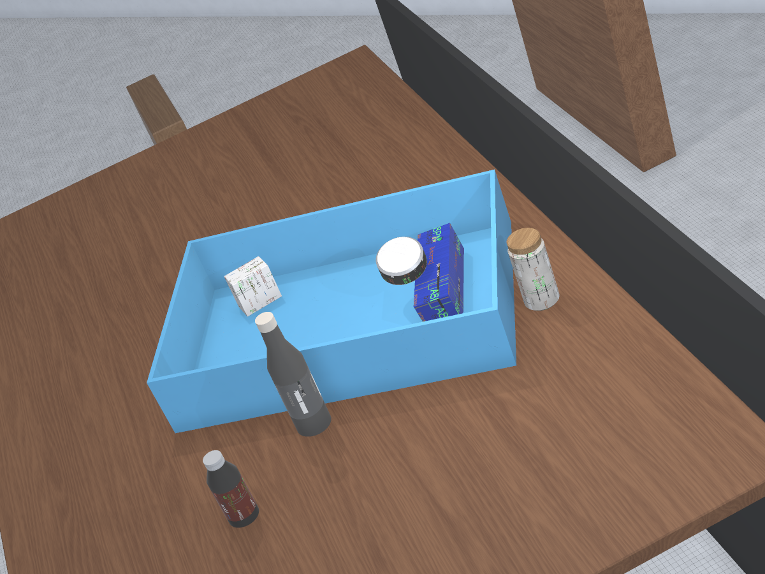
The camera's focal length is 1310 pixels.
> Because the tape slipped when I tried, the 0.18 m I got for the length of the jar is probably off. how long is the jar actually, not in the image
0.14 m
